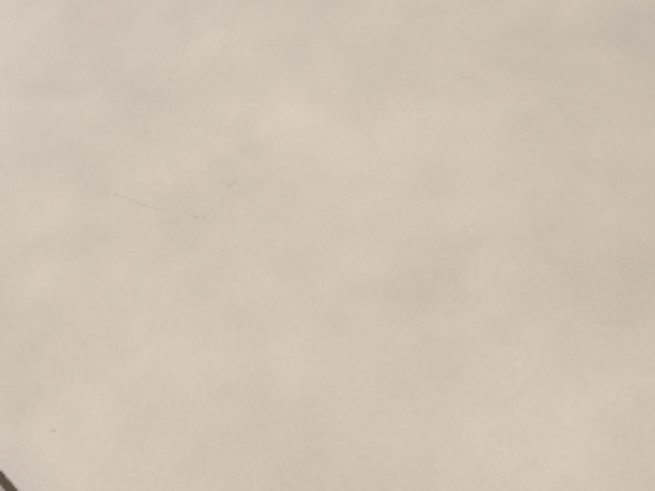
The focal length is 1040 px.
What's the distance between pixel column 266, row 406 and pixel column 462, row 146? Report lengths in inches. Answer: I'd say 3.4 inches.
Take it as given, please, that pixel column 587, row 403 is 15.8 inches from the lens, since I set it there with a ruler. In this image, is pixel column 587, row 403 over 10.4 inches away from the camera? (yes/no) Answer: Yes.
